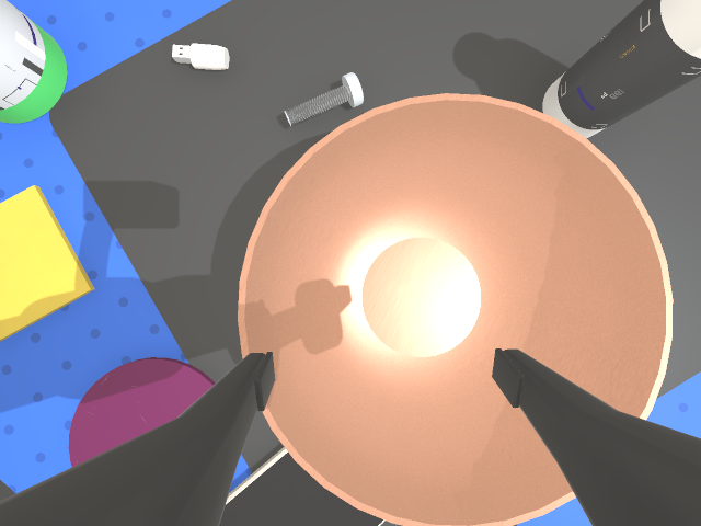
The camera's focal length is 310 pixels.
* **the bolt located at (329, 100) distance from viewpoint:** 0.193 meters
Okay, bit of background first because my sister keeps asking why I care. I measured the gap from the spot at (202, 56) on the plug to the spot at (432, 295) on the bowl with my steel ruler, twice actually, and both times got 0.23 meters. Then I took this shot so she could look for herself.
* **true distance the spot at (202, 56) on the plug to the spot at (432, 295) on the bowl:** 0.23 meters
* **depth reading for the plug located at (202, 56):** 0.214 meters
